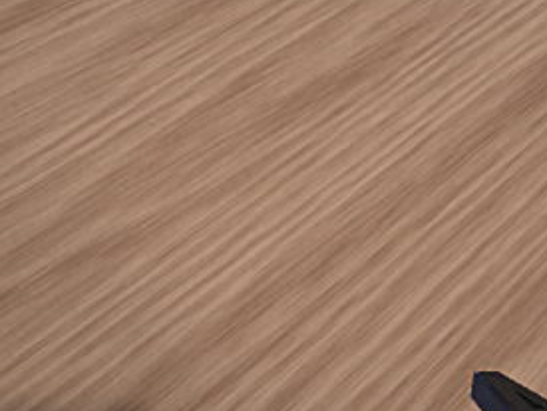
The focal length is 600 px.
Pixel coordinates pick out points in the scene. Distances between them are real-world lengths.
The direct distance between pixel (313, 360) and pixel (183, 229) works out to 7 cm.
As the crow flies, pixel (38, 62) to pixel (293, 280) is 13.7 cm.
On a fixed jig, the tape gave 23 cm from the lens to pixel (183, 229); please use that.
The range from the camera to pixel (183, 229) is 23 cm.
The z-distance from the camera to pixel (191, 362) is 21.7 cm.
